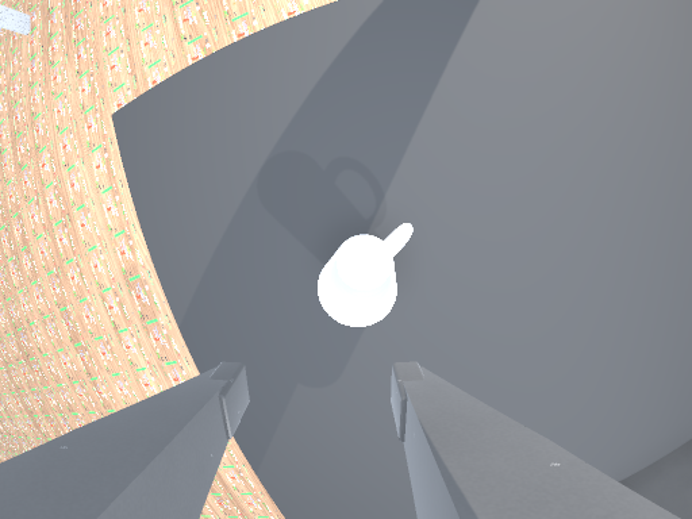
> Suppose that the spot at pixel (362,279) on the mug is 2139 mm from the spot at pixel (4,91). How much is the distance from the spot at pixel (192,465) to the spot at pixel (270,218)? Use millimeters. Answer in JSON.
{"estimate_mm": 368}
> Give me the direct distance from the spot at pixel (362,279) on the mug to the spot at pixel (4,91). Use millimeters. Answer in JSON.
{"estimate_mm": 2139}
